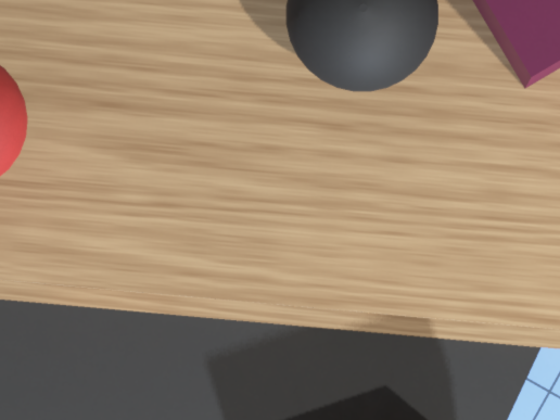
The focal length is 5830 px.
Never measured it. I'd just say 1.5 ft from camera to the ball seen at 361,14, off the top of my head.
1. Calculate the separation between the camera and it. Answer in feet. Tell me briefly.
Around 8.2 ft.
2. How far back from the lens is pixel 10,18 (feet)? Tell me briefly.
8.4 ft or so.
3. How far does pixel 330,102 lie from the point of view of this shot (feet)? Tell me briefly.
It's about 8.4 ft away.
